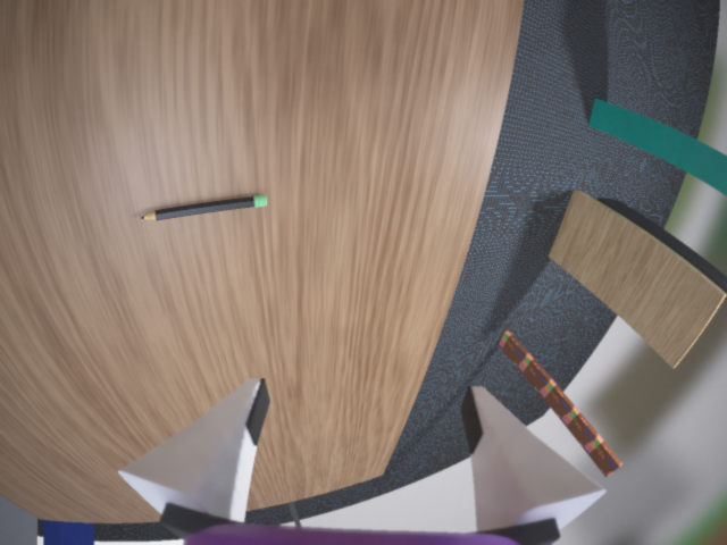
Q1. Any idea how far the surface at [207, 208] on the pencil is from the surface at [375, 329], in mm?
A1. 262

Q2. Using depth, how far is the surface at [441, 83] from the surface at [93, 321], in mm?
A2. 415

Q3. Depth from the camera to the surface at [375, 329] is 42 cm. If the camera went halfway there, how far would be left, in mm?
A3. 210

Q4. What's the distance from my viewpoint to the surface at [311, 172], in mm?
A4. 270

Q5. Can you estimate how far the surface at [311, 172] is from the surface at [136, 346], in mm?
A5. 261

